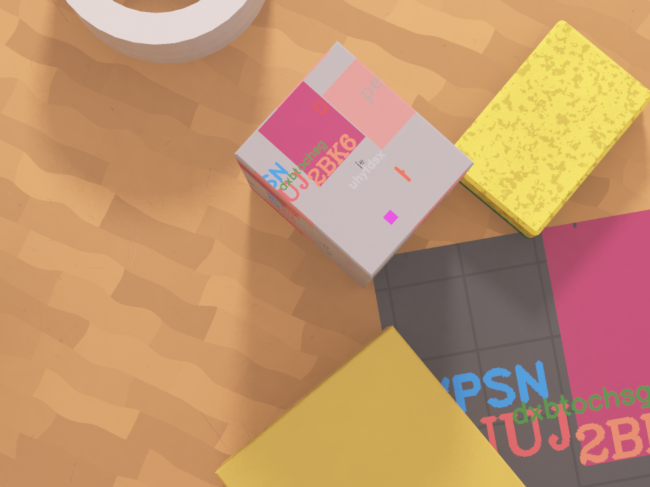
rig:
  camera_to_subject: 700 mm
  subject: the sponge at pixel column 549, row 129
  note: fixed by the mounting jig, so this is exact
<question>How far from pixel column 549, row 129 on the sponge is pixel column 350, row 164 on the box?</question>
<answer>about 145 mm</answer>
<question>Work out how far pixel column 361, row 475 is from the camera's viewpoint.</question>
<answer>about 653 mm</answer>
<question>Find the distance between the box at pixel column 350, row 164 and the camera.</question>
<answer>about 593 mm</answer>
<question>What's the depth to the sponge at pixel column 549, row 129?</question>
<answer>700 mm</answer>
